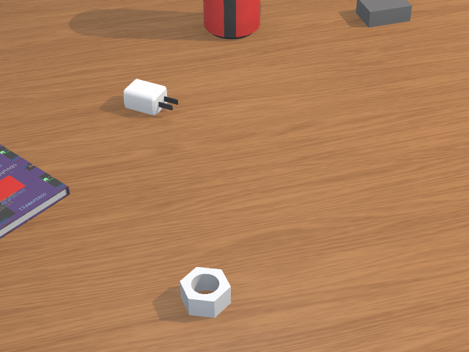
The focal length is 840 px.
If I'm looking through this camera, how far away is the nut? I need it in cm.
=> 70.7 cm
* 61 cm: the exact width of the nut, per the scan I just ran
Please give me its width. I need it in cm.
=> I think there's been a mix-up: it looks like 4.2 cm, not 61 cm.
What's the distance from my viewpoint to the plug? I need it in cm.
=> 94.8 cm
